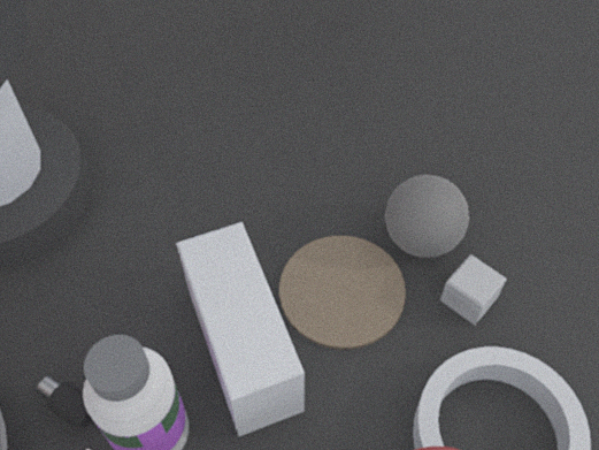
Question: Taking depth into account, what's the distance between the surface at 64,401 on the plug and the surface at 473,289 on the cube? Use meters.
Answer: 0.261

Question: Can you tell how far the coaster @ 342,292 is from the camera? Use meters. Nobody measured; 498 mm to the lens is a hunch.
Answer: 0.491

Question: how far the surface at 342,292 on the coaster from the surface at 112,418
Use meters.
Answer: 0.182

